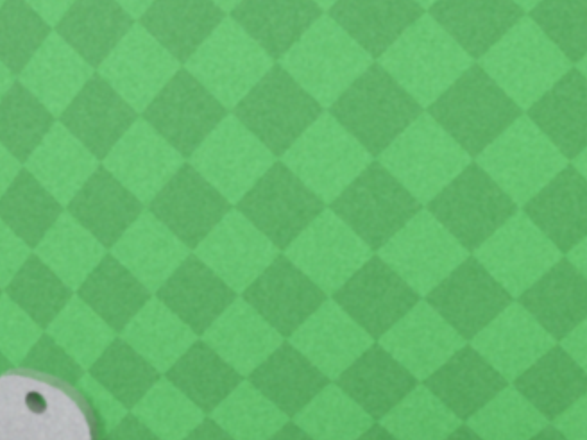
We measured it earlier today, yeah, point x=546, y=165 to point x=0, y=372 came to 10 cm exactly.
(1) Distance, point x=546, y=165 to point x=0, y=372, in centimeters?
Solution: 10 cm
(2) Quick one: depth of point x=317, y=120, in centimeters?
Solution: 10.8 cm
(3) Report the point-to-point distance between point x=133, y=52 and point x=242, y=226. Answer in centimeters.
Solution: 3.1 cm
